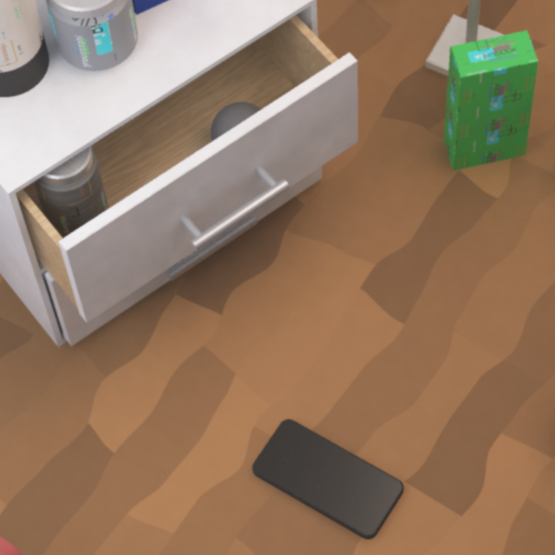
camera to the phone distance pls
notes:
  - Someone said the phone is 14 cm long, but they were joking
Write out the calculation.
True size ~ 14.0 cm
Endpoints: (267, 443), (388, 513)
Size in pixels = sqrt((388 - 267)**2 + (513 - 443)**2) = 140 px
Focal length ~ 1880 px
Depth = focal length * true size / size in pixels = 1880 * 14.0 / 140 = 188.0 cm
